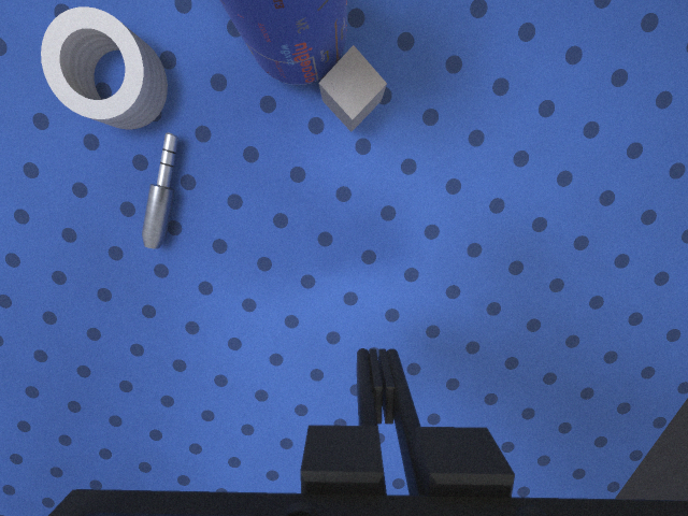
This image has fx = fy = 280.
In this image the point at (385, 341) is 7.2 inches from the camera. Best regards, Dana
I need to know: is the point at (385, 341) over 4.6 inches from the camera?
Yes
